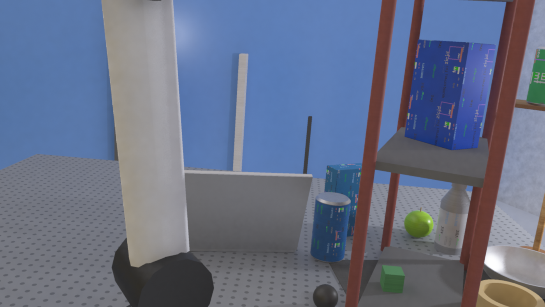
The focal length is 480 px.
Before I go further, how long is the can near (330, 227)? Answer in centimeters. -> 13 cm
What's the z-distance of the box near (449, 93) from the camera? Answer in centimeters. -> 73 cm
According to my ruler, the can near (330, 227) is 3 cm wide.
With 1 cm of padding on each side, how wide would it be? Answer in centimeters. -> 5 cm
